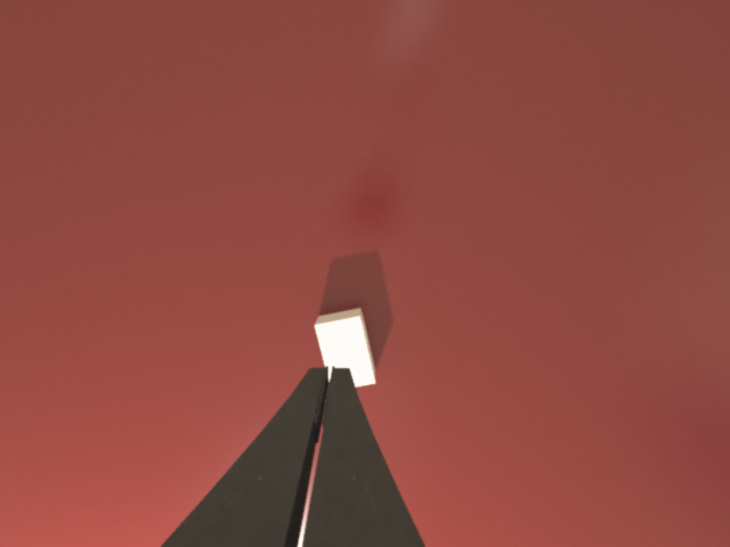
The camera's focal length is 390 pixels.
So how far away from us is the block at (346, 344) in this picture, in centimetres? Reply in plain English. Approximately 35.8 cm.
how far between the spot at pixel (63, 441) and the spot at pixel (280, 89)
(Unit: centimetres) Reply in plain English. It comes to 42.8 cm.
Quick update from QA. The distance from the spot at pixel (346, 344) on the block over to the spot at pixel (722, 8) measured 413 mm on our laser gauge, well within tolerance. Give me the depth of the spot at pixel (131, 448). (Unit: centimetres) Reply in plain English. It's 41.8 cm away.
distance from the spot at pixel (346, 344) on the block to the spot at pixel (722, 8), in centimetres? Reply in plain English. It comes to 41.3 cm.
